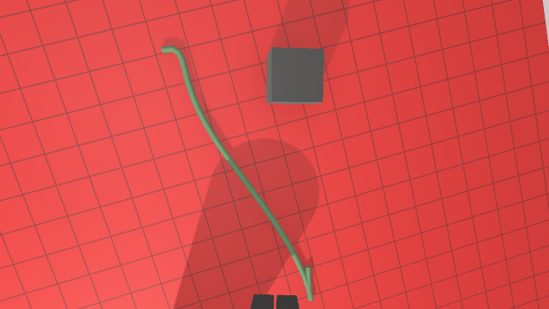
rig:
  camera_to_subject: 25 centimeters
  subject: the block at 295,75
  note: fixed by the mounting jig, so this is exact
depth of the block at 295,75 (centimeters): 25
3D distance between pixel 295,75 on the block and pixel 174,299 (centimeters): 22.6
